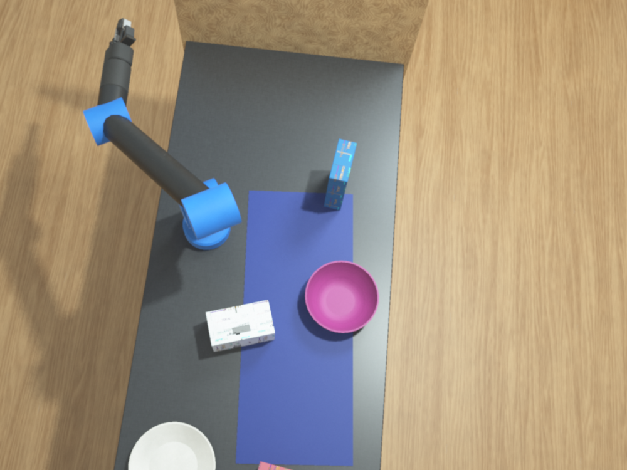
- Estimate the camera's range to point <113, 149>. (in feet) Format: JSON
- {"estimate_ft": 7.8}
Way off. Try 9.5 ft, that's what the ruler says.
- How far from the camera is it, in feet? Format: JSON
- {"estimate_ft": 9.5}
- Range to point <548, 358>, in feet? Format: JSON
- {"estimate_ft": 8.9}
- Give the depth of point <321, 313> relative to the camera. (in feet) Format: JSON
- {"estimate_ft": 6.3}
